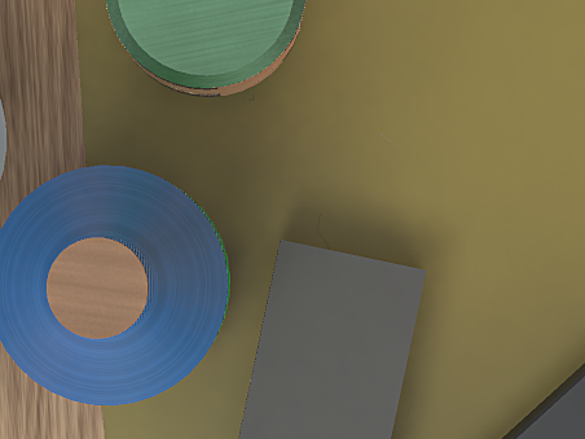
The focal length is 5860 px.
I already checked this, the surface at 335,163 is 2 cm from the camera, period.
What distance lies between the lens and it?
I think there's been a mix-up: it looks like 2.04 m, not 2 cm.
